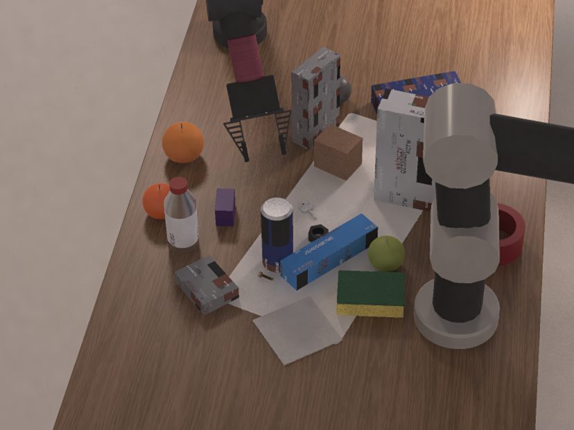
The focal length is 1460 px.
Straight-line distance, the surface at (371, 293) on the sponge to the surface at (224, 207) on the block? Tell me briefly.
Roughly 0.32 m in a straight line.
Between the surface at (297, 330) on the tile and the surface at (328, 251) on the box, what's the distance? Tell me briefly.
Just about 0.16 m.
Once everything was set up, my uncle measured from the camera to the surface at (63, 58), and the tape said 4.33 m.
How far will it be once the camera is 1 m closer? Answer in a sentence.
That would be 3.33 m.
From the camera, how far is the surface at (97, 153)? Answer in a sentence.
It's 4.03 m away.
